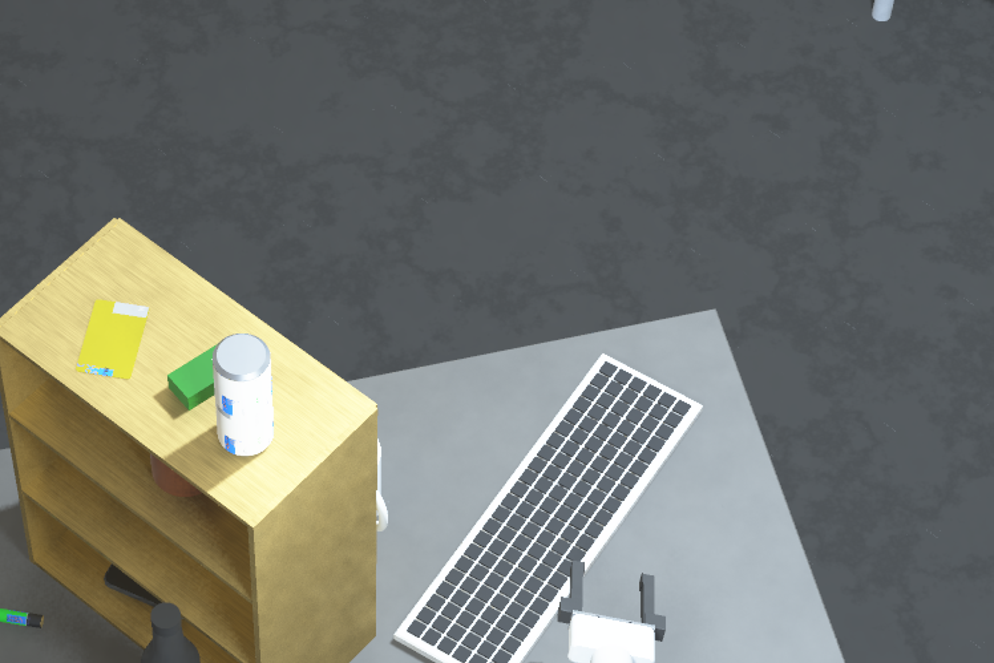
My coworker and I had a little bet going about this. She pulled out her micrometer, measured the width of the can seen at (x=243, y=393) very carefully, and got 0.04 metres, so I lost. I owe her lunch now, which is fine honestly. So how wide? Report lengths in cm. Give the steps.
Physical size = 4.0 cm (from the question)
So the width is 4.0 cm.
